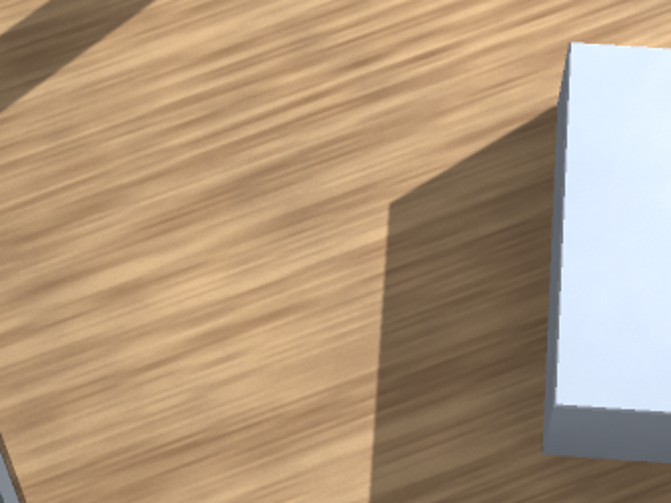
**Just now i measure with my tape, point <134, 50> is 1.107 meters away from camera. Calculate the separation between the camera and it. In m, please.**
1.107 meters

